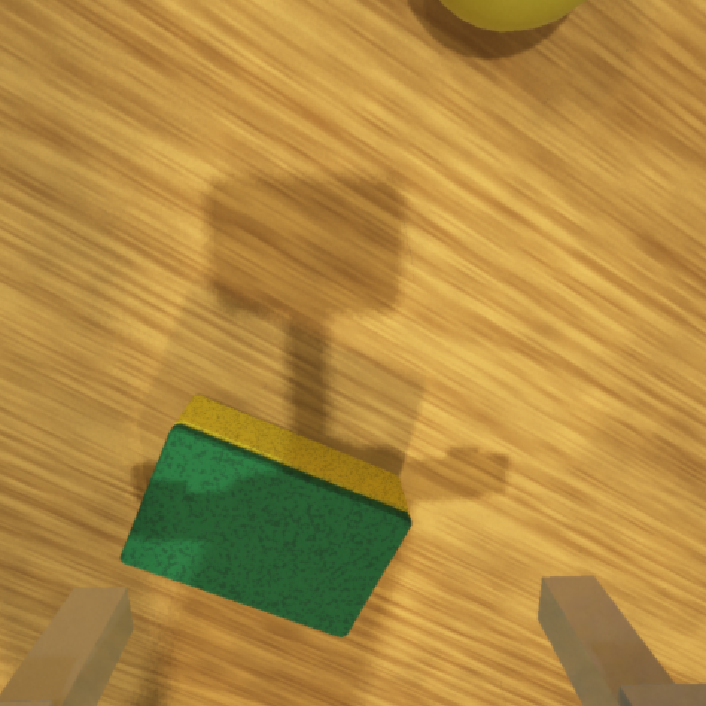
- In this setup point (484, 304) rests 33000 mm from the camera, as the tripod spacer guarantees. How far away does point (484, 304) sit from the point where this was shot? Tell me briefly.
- I think there's been a mix-up: it looks like 230 mm, not 33000 mm.
